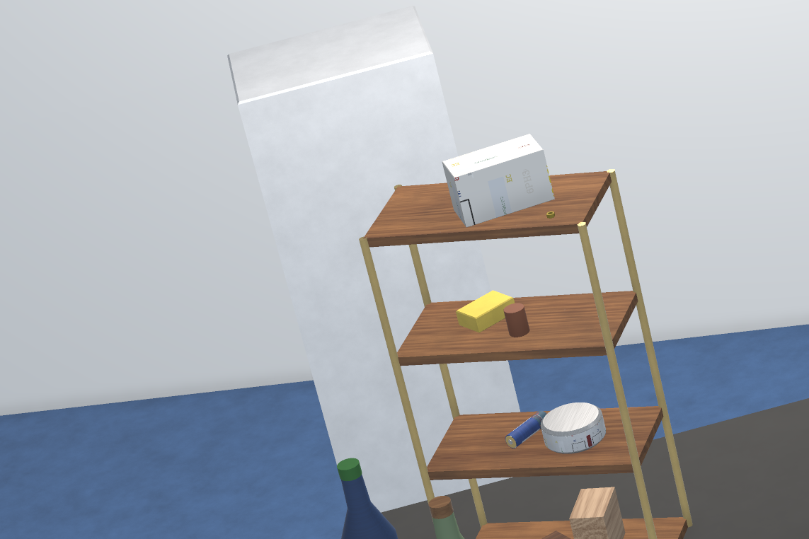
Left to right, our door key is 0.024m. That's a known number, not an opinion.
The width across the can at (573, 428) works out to 0.08m.
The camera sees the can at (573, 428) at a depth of 4.17m.
